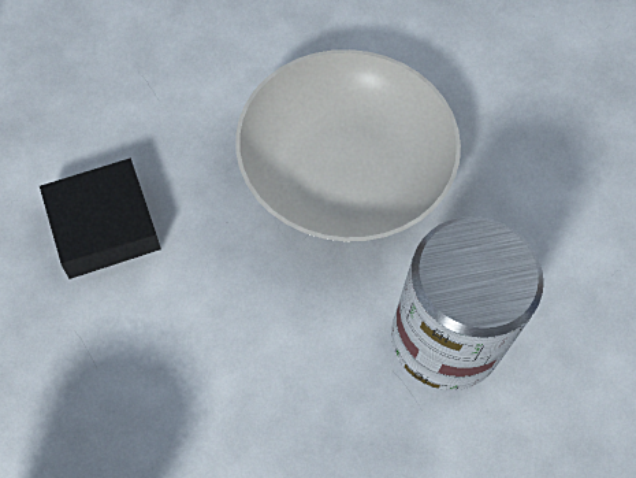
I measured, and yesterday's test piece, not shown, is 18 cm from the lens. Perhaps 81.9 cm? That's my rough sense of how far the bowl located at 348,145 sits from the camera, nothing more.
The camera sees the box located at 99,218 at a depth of 59.2 cm.
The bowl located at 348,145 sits 64.9 cm from the camera.
